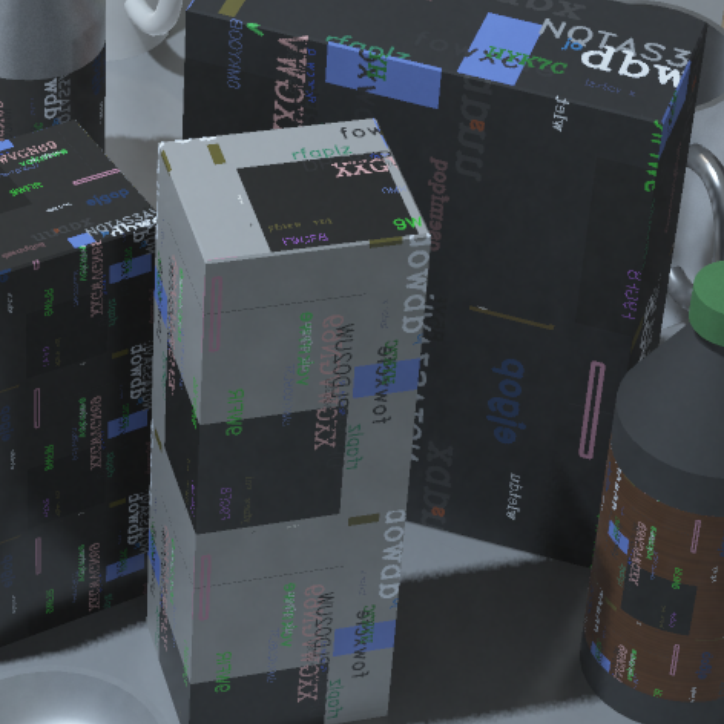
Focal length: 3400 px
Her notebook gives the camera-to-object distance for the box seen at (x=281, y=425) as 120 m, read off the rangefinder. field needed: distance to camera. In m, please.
It looks closer to 1.08 m, so I'd double-check that 120 m.
